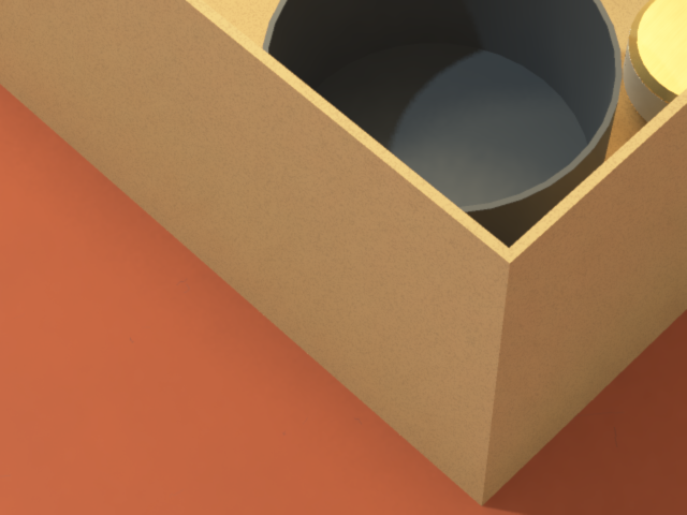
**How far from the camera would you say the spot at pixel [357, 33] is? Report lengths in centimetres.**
105.9 cm

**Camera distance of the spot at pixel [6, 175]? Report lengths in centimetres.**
105 cm

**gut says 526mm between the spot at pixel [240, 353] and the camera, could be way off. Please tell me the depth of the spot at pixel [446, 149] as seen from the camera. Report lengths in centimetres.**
104.7 cm

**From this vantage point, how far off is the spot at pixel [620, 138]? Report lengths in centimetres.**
105.4 cm

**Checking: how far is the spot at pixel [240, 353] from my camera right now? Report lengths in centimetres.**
99.5 cm

